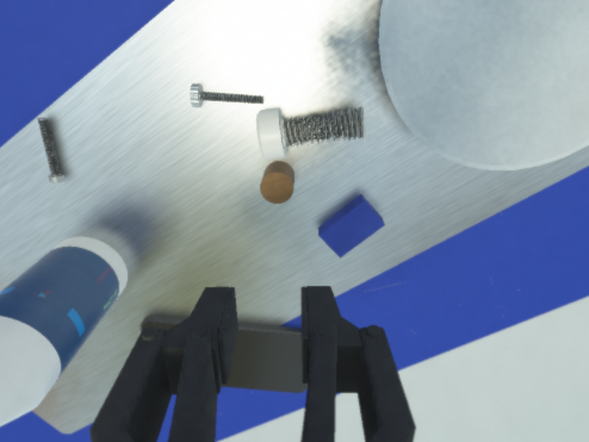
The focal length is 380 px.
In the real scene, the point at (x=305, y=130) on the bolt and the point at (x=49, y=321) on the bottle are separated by 18.4 centimeters, point to point.
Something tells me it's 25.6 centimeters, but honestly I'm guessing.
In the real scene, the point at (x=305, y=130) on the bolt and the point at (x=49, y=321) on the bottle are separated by 18.4 centimeters, point to point.
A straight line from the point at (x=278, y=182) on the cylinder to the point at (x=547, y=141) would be 16.7 centimeters long.
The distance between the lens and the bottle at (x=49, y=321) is 21.9 centimeters.
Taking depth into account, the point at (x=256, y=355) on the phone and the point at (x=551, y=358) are 130.3 centimeters apart.
